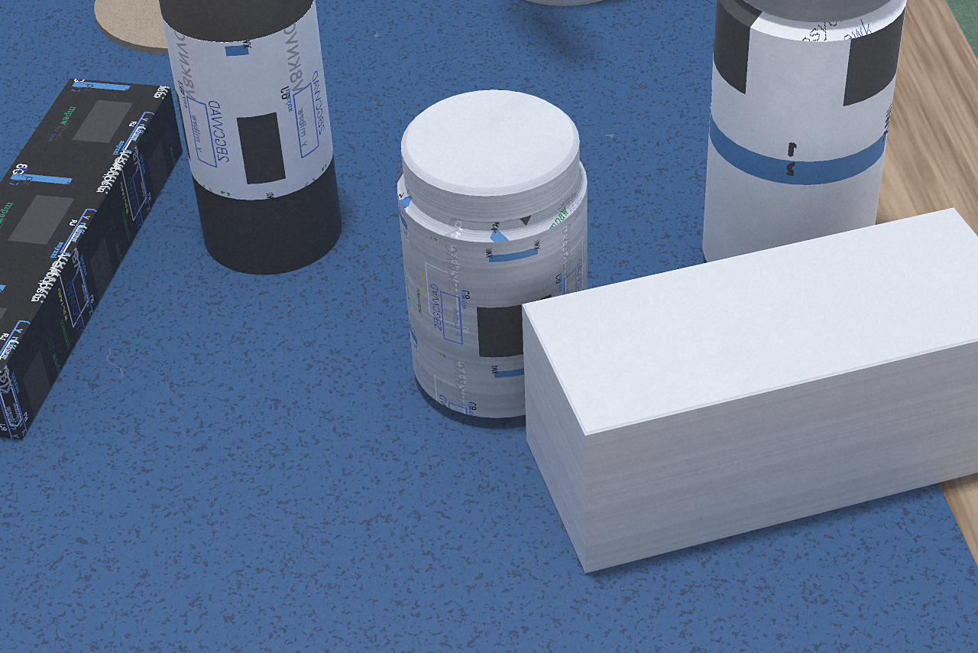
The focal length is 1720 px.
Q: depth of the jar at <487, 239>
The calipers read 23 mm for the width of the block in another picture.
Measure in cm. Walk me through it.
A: Real size ≈ 12.2 cm
Endpoints: (492, 90), (492, 417)
Size in pixels = 417 - 90 = 327 px
Distance from the camera = focal length * real size / size in pixels = 1720 * 12.2 / 327 = 64.2 cm
